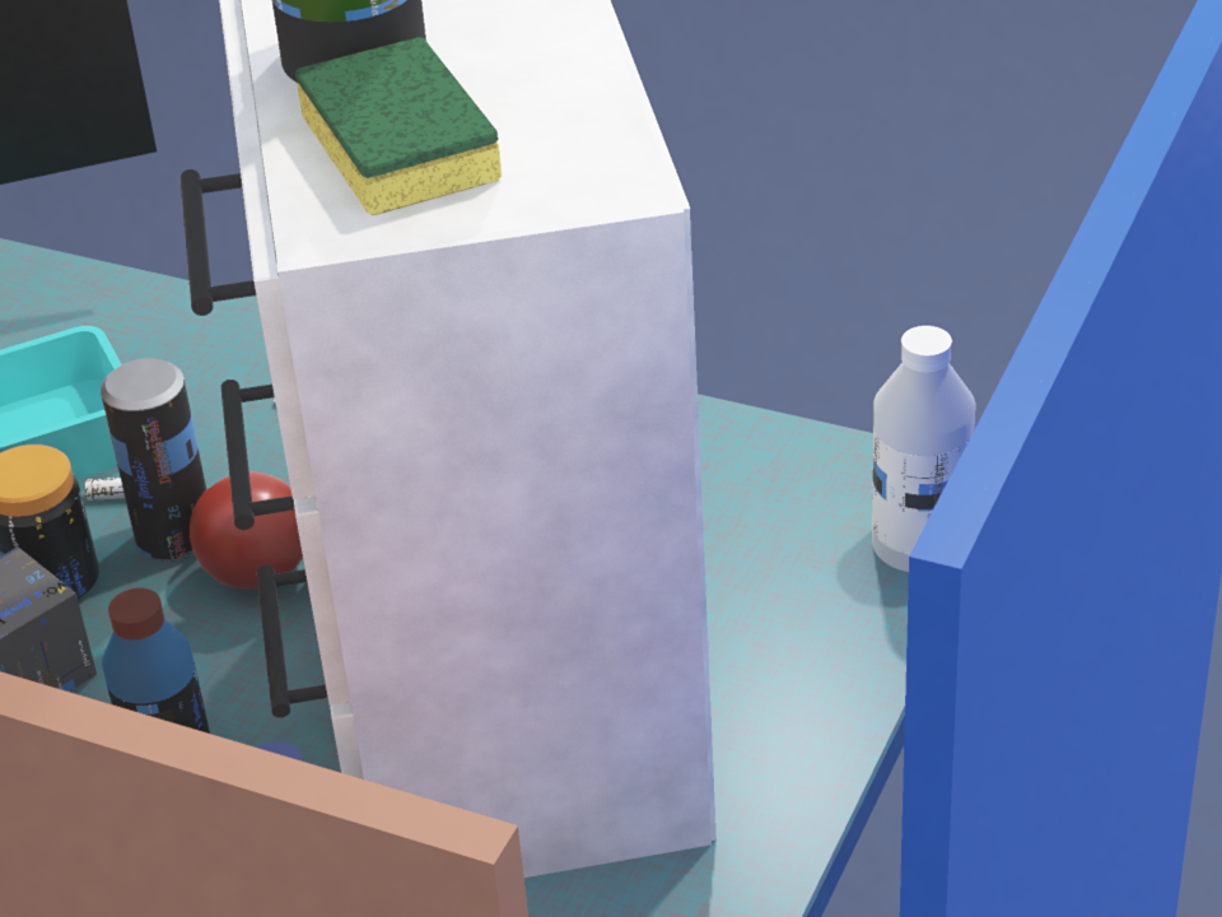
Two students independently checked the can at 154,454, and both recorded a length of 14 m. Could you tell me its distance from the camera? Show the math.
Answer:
14 m can't be right, so I'll go by the picture.
Actual size ≈ 14.0 cm
Edge pixels: (136, 359), (180, 560)
Size in the image = √((180 − 136)² + (560 − 359)²) = 206 px
Focal length ≈ 2470 px
Distance from the camera = focal length × actual size / size in the image = 2470 × 14.0 / 206 = 167.9 cm
